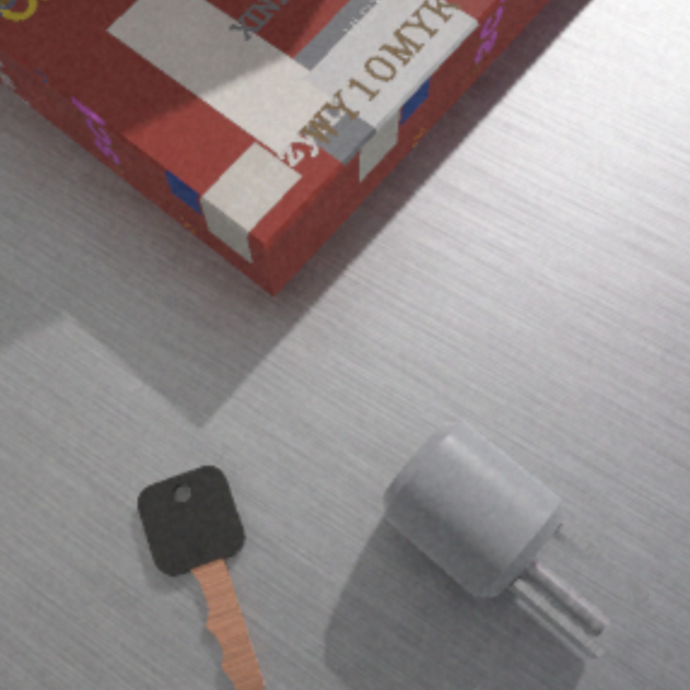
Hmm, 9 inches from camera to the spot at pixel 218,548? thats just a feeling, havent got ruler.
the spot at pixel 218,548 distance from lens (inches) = 7
